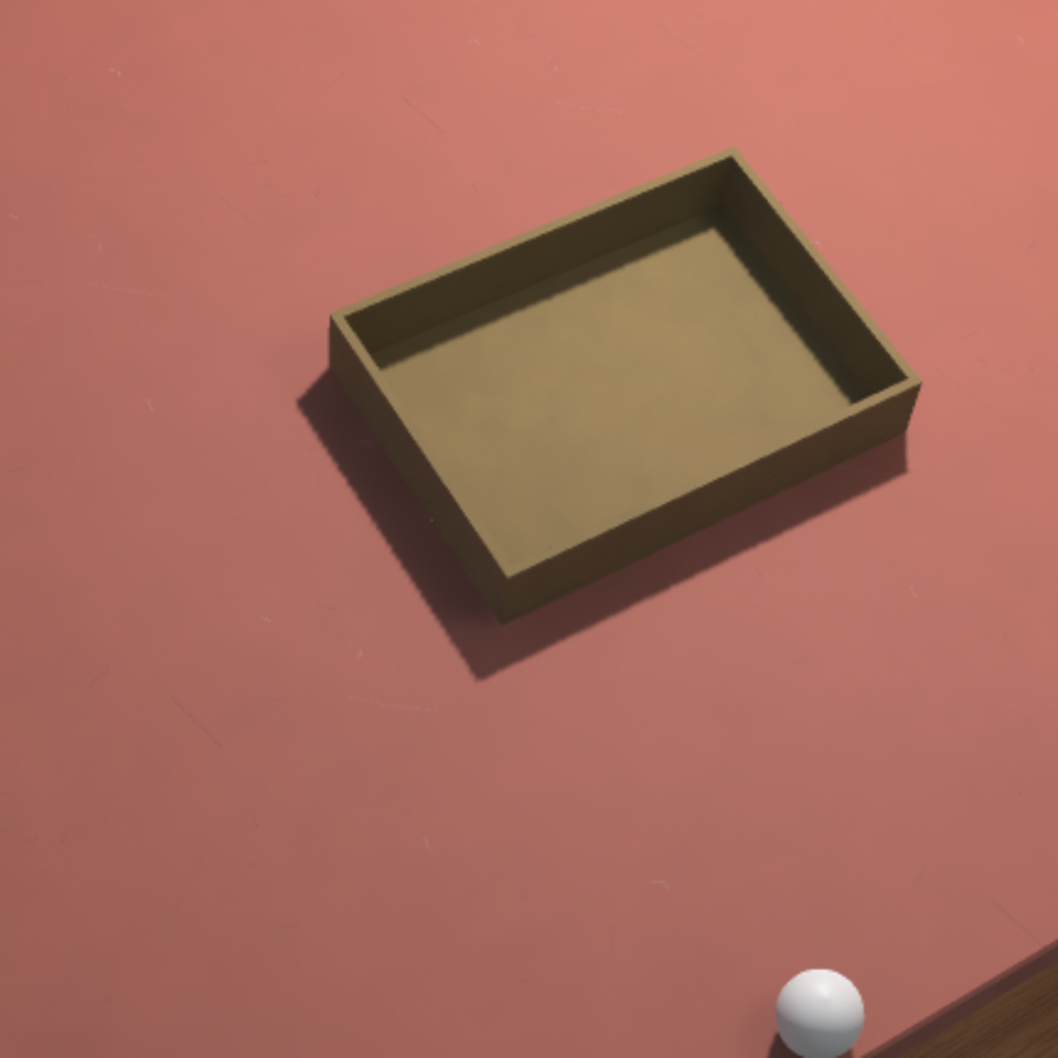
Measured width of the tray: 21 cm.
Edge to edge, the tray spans 21 cm.
